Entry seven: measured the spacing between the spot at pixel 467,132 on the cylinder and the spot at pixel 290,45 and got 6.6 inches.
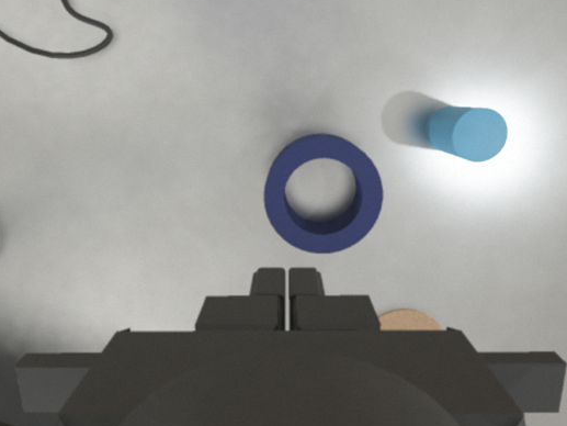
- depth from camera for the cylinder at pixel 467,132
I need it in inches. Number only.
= 13.3
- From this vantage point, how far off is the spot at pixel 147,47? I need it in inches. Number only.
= 15.6
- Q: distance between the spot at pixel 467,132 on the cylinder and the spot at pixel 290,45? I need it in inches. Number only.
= 6.6
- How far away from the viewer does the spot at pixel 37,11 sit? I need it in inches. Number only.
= 15.4
